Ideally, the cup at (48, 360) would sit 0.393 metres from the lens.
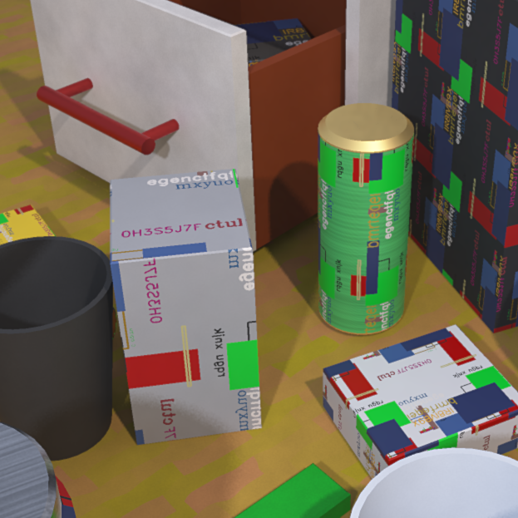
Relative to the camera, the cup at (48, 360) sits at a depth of 0.459 metres.
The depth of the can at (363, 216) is 0.54 metres.
